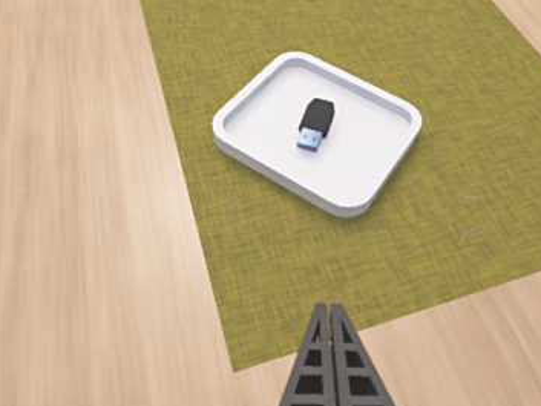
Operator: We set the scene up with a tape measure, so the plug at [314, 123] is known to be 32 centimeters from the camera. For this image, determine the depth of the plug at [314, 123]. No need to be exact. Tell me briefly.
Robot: The distance between the lens and the plug at [314, 123] is 32 centimeters.
